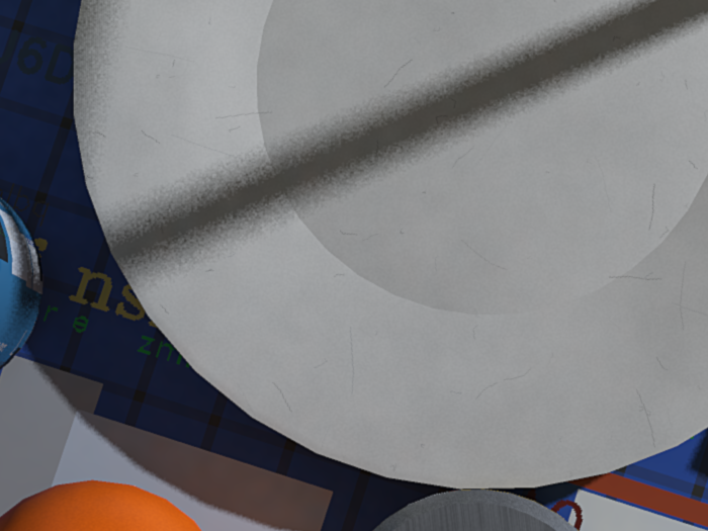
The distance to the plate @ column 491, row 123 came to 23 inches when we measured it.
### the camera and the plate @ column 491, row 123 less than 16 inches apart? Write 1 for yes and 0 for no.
0

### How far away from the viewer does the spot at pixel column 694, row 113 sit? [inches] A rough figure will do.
23 inches

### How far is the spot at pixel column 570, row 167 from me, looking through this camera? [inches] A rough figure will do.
23 inches

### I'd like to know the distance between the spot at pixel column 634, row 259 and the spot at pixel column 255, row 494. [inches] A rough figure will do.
4 inches

